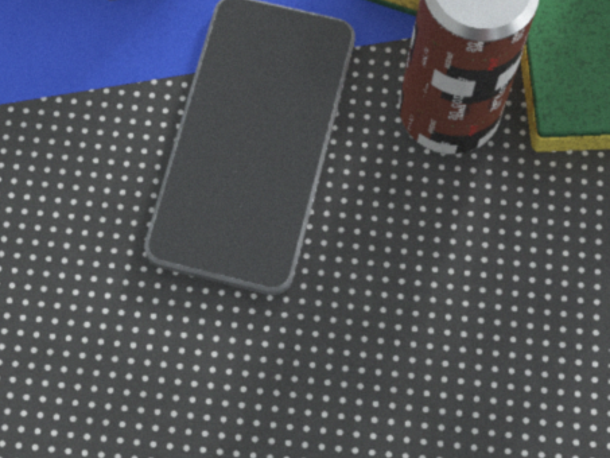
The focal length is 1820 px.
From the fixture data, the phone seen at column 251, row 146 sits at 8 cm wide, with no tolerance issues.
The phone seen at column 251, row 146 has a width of 8 cm.
